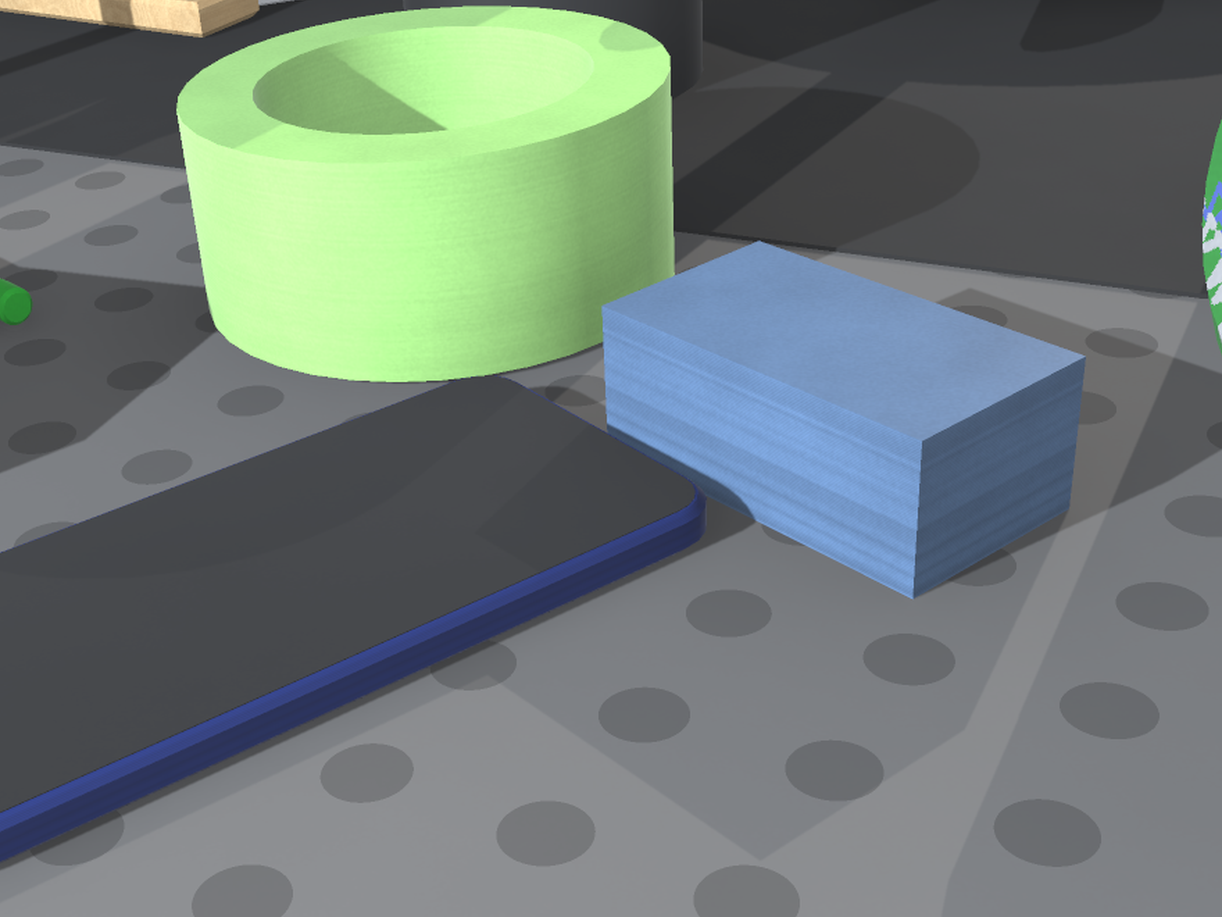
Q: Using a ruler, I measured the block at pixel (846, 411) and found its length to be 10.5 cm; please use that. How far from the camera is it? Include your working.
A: Actual span ≈ 10.5 cm (given)
Edges: (602, 337), (1070, 502)
Span in pixels = √((1070 − 602)² + (502 − 337)²) = 496 px
Focal length ≈ 1830 px
Distance from the camera = focal length × actual span / span in pixels = 1830 × 10.5 / 496 = 38.7 cm
